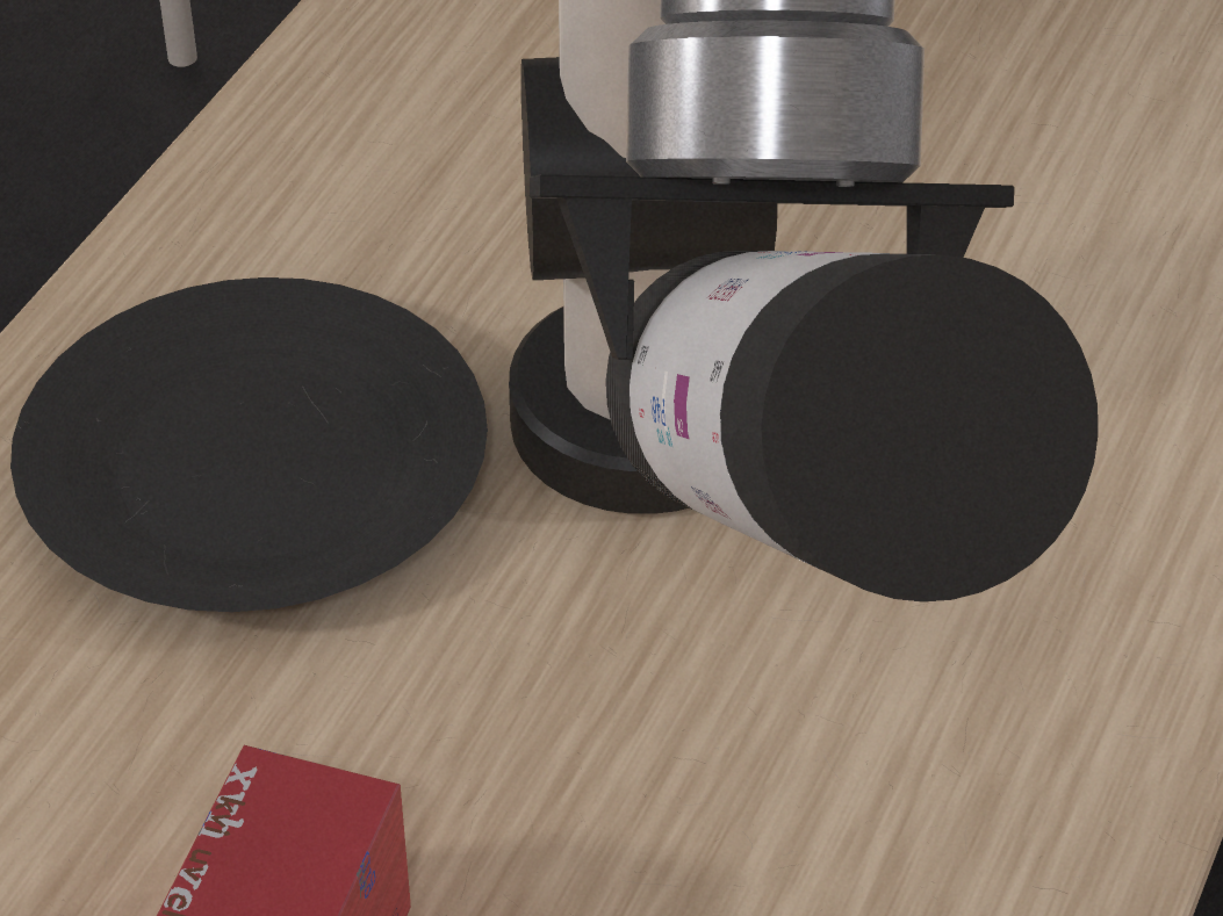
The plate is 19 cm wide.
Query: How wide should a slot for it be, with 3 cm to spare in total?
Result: 22 cm
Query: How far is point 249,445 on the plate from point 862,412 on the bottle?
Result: ~60.6 cm
